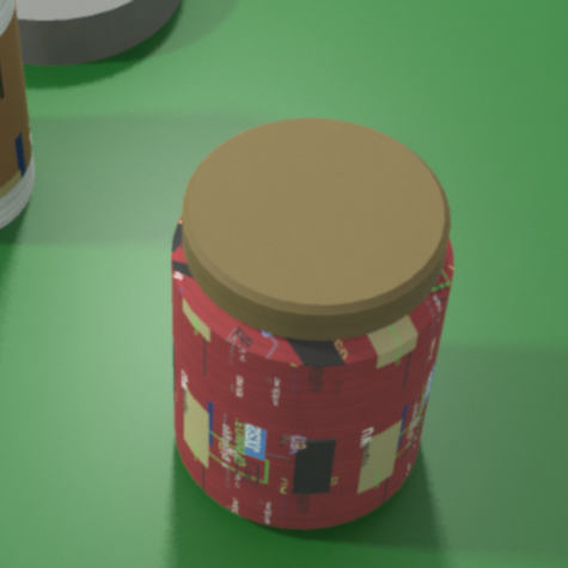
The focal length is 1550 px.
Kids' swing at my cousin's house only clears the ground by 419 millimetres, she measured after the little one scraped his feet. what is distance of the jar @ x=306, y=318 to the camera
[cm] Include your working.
Physical span ≈ 7.9 cm
Edge pixels: (172, 322), (443, 322)
Span in the image = 443 - 172 = 271 px
Depth = focal length × physical span / span in the image = 1550 × 7.9 / 271 = 45.2 cm
